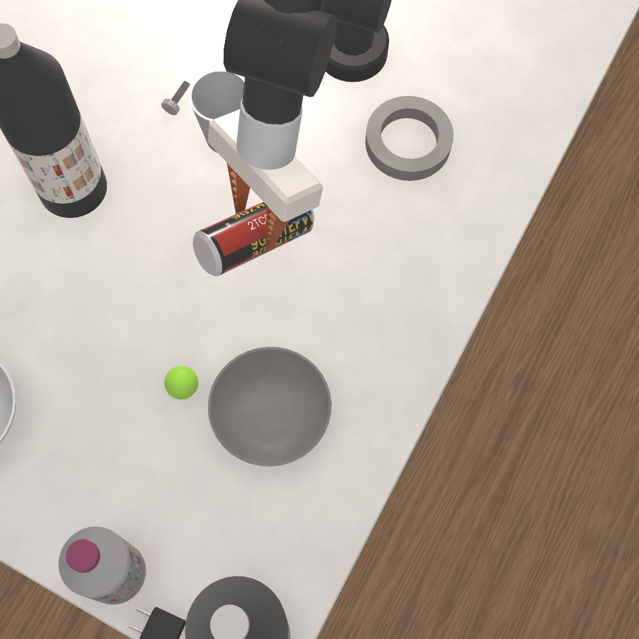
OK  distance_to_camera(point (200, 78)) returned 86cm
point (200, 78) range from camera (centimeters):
86
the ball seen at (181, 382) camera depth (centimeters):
80.2
